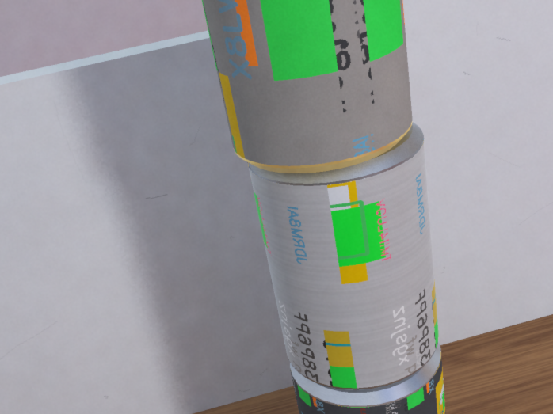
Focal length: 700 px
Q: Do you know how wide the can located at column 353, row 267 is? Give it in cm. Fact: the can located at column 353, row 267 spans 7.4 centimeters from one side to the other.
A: 7.4
